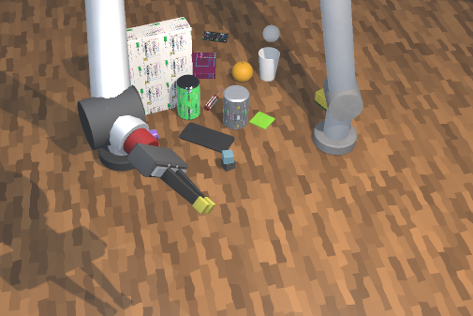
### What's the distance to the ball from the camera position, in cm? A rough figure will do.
216 cm

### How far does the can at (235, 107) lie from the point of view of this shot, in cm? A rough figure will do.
183 cm

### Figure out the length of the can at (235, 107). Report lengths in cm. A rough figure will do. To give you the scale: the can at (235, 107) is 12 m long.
I think there's been a mix-up: it looks like 12 cm, not 12 m.

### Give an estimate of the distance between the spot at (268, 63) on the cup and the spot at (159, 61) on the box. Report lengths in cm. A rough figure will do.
36 cm

